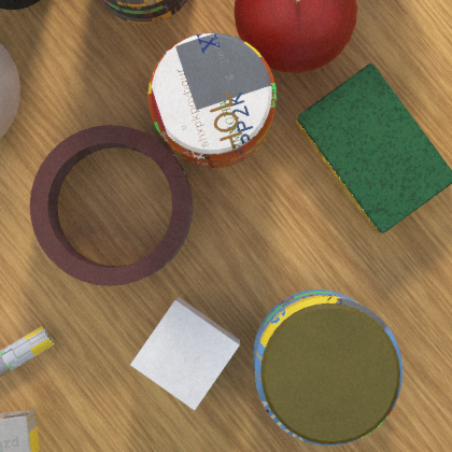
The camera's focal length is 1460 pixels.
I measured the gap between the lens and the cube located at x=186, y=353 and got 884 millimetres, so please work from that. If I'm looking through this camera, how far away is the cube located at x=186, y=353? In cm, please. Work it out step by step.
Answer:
Distance = 88.4 cm (given)
No estimate is needed, so the answer is 88.4 cm.
